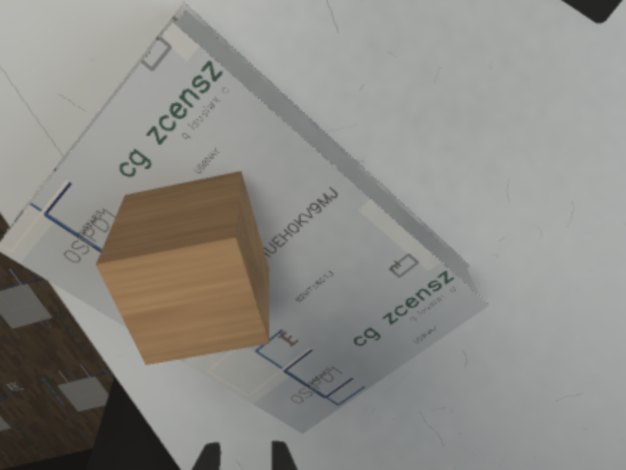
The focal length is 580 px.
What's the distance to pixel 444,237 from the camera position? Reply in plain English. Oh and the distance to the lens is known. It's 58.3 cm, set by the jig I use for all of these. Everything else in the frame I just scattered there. 58.3 cm from the camera.
